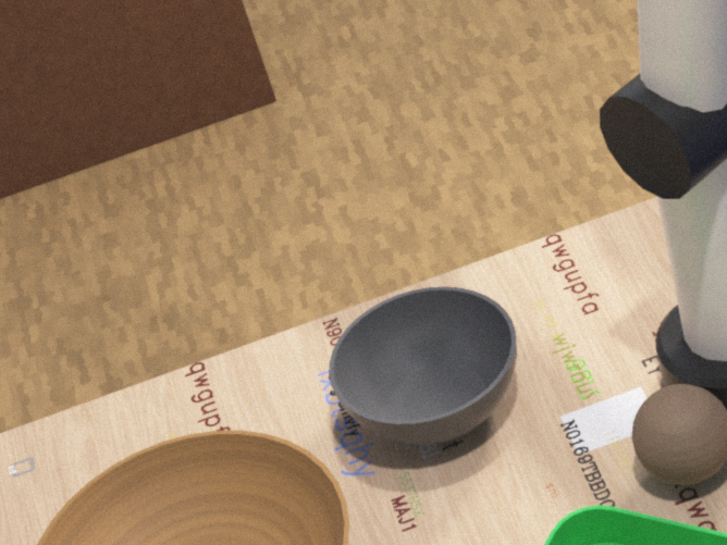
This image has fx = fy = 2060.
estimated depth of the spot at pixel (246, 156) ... 287 cm
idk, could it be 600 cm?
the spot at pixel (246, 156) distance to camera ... 287 cm
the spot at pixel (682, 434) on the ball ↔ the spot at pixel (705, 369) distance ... 7 cm
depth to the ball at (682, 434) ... 113 cm
